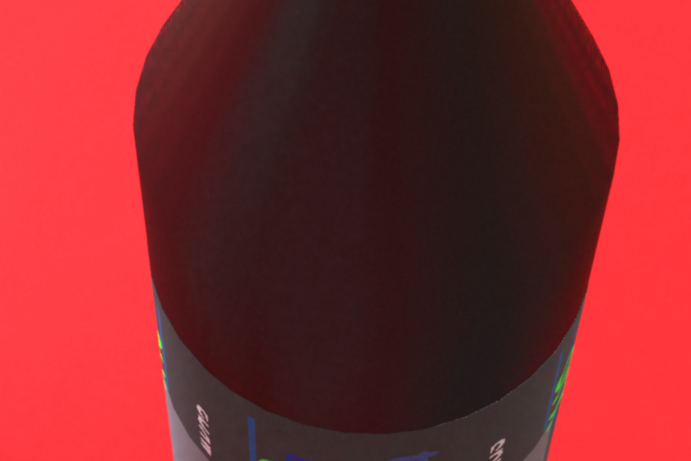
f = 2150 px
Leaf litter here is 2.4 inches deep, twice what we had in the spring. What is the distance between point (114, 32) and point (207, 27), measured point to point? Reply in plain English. About 11 inches, straight-line.
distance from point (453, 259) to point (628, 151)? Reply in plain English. Around 10 inches, point to point.
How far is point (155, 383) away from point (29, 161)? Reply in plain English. Approximately 3 inches.
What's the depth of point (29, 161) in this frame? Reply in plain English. 22 inches, roughly.
